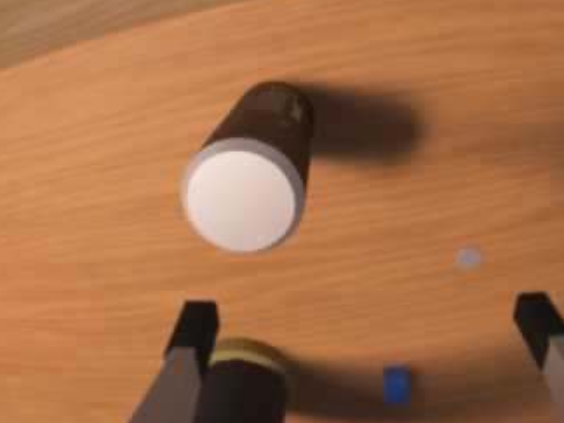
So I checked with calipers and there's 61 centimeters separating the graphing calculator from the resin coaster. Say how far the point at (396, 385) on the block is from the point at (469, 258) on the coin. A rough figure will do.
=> approx 13 centimeters
